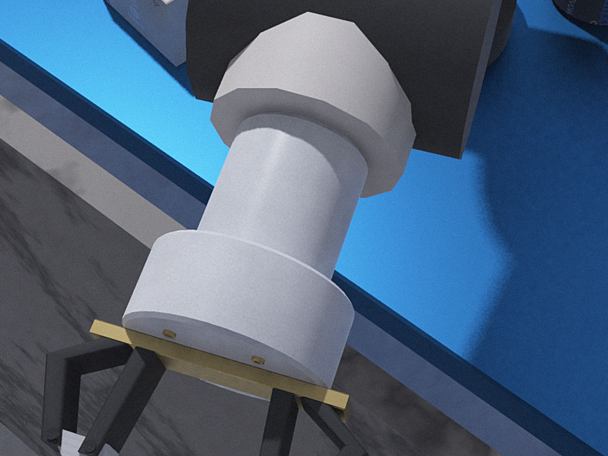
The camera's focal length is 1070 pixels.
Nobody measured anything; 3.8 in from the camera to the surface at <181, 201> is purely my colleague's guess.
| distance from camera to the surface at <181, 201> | 59.1 in |
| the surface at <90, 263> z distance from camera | 24.1 in |
